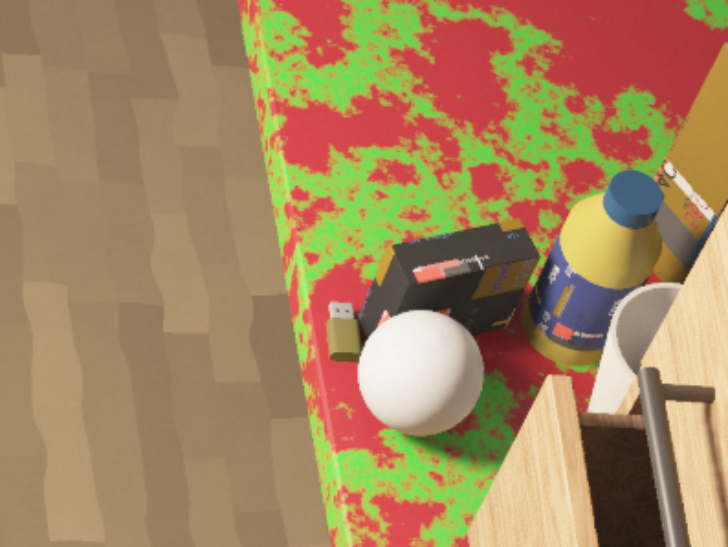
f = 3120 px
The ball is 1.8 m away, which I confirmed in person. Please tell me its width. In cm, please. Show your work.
Distance = 180.0 cm (your figure)
Edges: (358, 372), (483, 372)
Span in pixels = 483 - 358 = 125 px
Physical span = distance · span in pixels / focal length = 180.0 · 125 / 3120 = 7.2 cm
